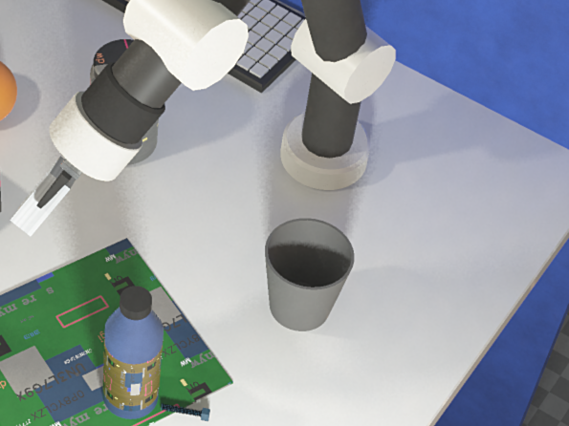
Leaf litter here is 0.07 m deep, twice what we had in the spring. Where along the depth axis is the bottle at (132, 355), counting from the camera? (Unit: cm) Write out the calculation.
Real size ≈ 5.4 cm
Endpoints: (104, 351), (161, 353)
Size in pixels = √((161 - 104)² + (353 - 351)²) = 57 px
Focal length ≈ 1630 px
Depth = focal length · real size / size in pixels = 1630 · 5.4 / 57 = 154.4 cm
